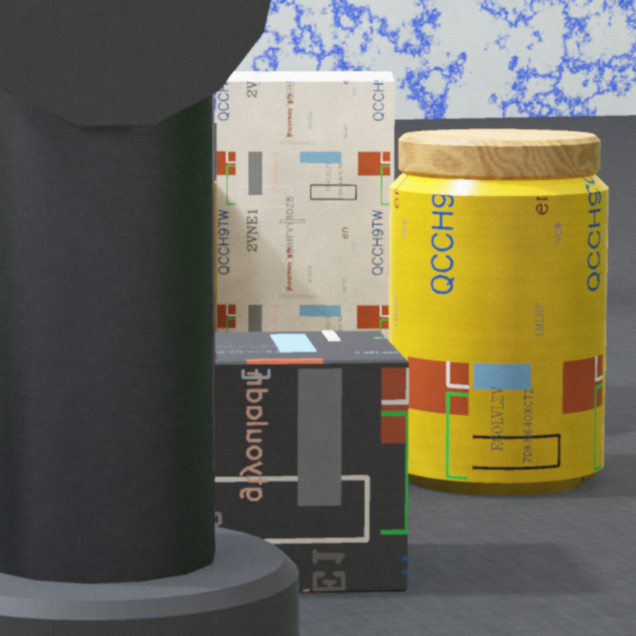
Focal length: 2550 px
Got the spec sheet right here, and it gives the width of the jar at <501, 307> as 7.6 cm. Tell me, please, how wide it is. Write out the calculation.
Physical size = 7.6 cm (from the question)
No estimate is needed, so the answer is 7.6 cm.
